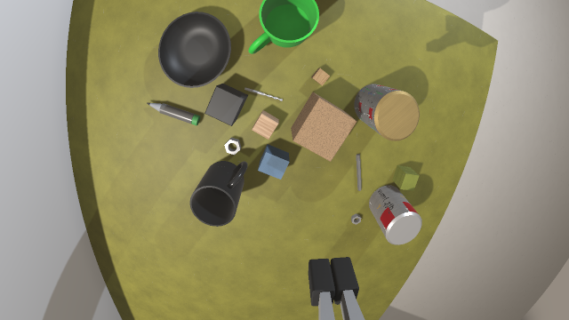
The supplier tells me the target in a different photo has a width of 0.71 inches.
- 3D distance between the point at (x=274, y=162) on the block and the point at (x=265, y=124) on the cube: 2.5 inches
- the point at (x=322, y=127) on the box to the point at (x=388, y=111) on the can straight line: 3.9 inches
